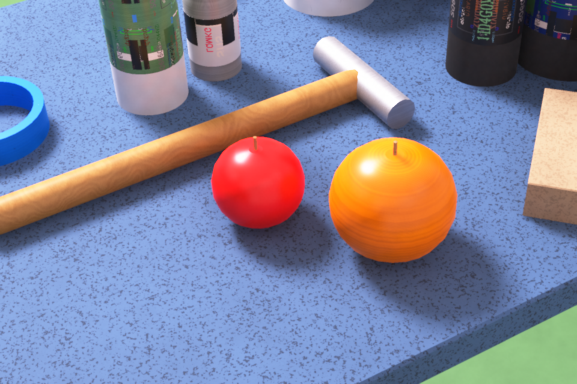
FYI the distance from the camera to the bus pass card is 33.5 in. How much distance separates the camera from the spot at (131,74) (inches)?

29.7 in.

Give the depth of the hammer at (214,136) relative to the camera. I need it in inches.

28.4 in.

